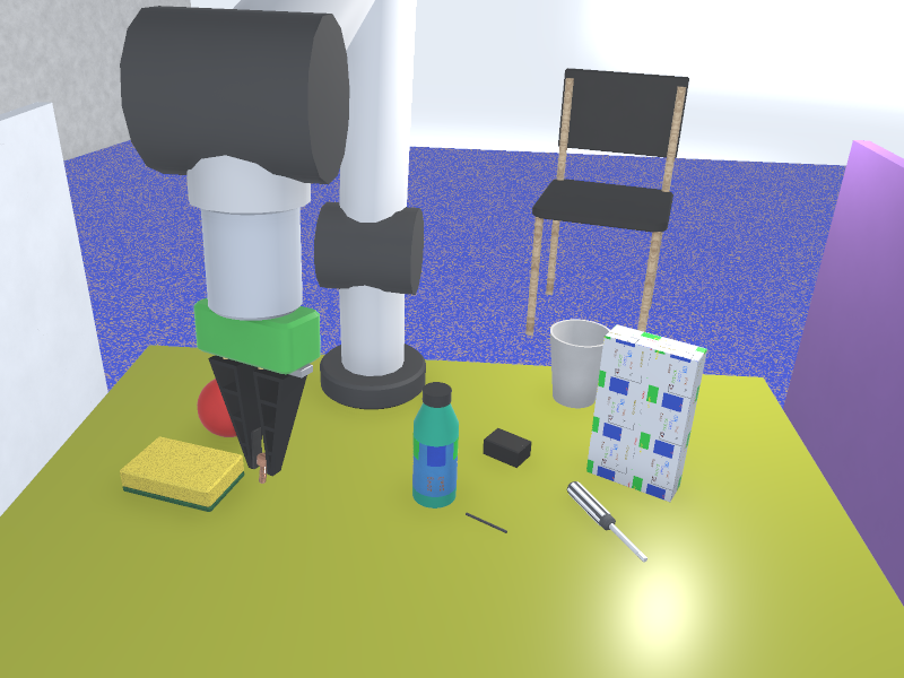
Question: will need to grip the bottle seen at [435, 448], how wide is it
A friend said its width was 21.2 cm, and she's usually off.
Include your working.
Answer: Depth ≈ 81.2 cm
Edges: (414, 444), (458, 446)
Size in pixels = sqrt((458 - 414)^2 + (446 - 444)^2) = 44 px
Focal length ≈ 780 px
Physical size = depth * size in pixels / focal length = 81.2 * 44 / 780 = 4.6 cm
